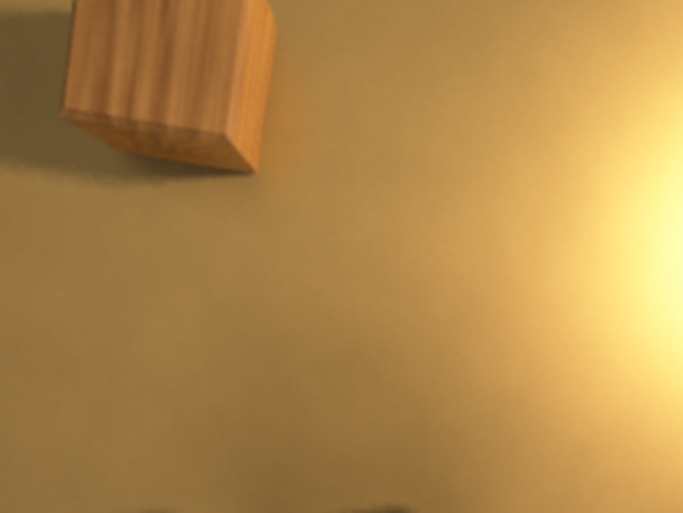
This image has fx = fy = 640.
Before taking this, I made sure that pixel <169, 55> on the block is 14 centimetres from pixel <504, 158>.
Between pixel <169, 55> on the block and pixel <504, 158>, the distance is 14 centimetres.
